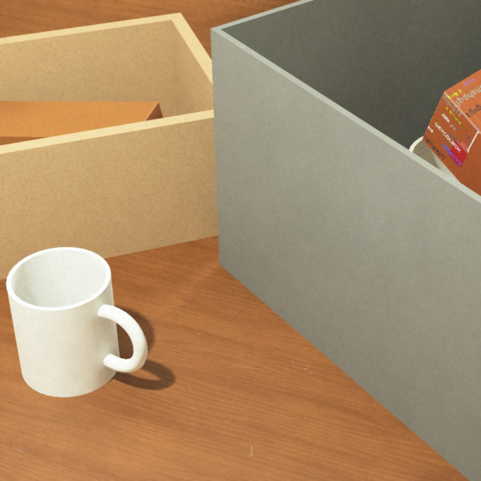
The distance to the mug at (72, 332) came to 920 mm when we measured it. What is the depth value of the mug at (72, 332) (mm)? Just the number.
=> 920
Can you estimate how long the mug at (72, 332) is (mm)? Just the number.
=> 123
